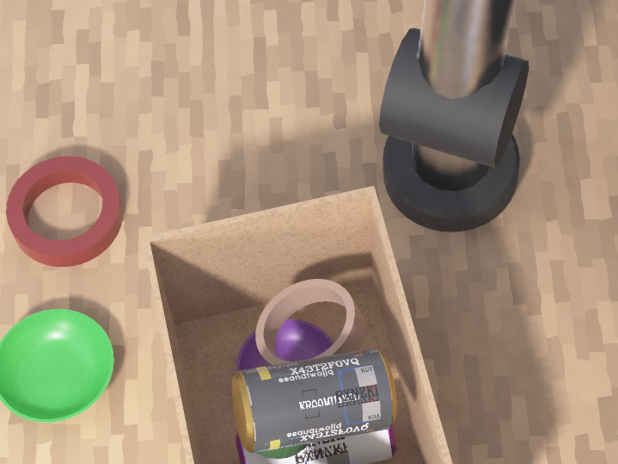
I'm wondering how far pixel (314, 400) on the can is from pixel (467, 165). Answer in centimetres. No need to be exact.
32 centimeters
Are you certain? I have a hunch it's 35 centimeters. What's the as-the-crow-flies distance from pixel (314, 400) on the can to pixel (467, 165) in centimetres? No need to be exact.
32 centimeters
